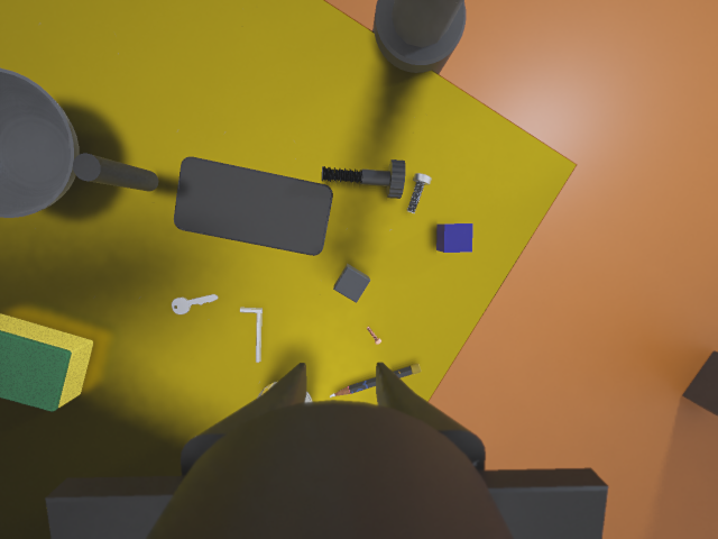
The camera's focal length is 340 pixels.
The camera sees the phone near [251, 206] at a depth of 36.1 cm.
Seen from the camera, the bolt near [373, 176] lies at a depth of 34.4 cm.
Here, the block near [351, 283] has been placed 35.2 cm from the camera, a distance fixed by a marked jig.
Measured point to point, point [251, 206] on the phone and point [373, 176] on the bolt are 12.9 cm apart.
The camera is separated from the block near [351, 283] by 35.2 cm.
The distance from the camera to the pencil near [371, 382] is 38.6 cm.
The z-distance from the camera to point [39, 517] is 40.2 cm.
